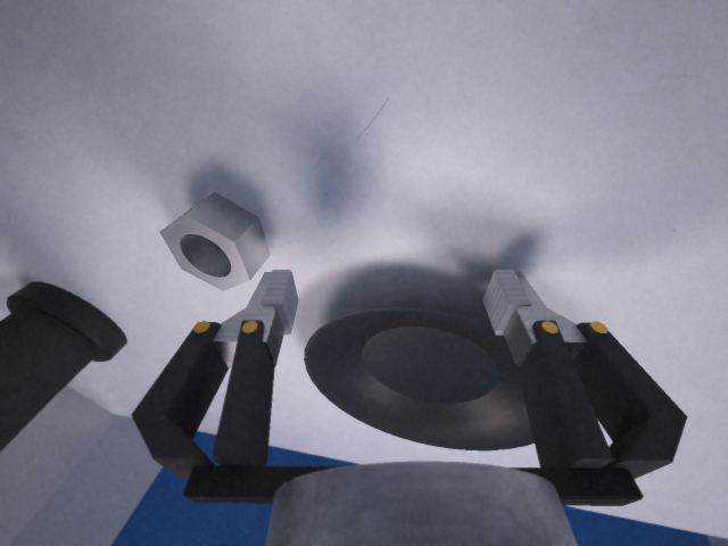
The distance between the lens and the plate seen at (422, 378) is 0.19 m.
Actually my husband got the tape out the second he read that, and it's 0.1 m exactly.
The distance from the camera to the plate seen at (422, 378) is 0.1 m.
